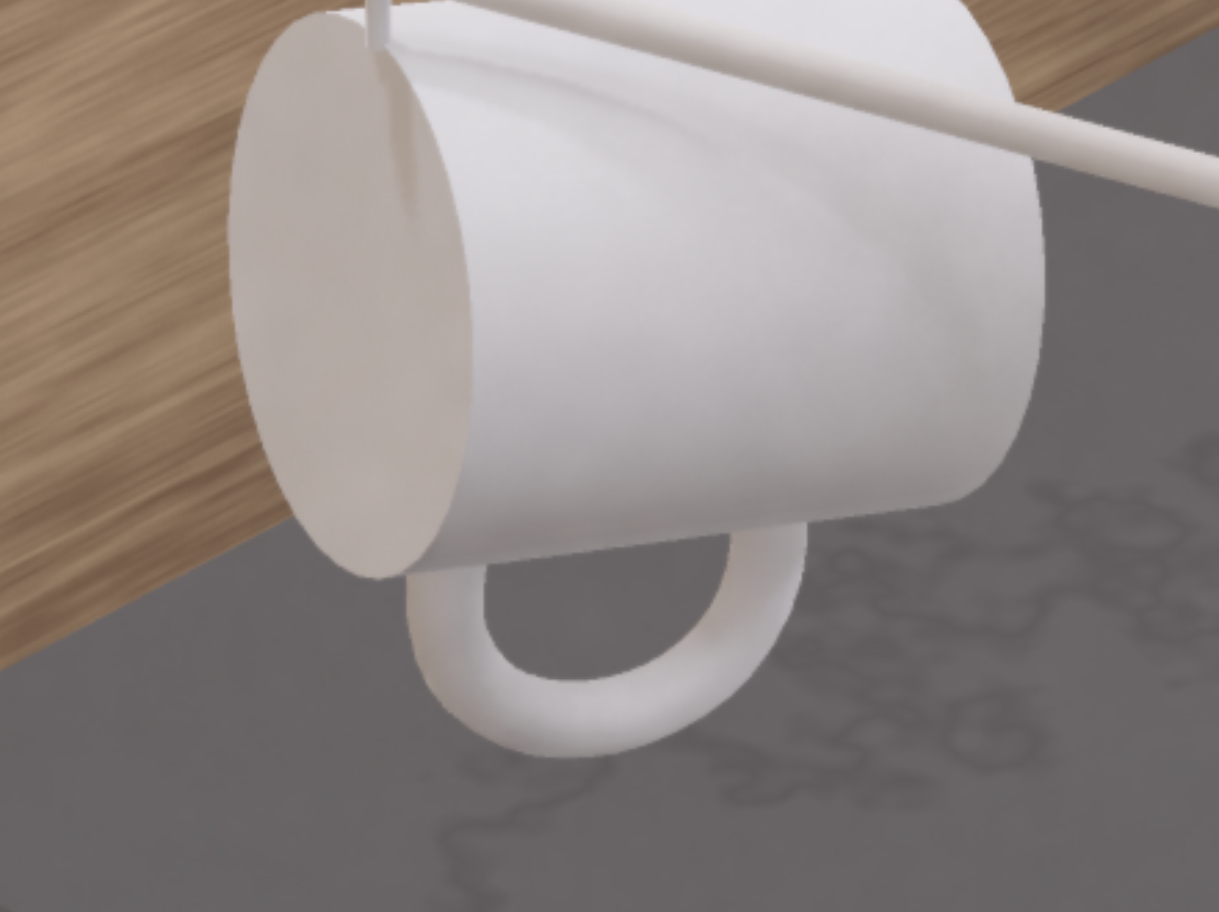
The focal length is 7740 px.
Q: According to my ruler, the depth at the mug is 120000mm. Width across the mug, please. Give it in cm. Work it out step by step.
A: 120000mm can't be right, so I'll go by the picture.
Depth ≈ 98.6 cm
Edge pixels: (233, 307), (948, 501)
Apparent size = √((948 - 233)² + (501 - 307)²) = 741 px
Actual size = depth · apparent size / focal length = 98.6 · 741 / 7740 = 9.4 cm
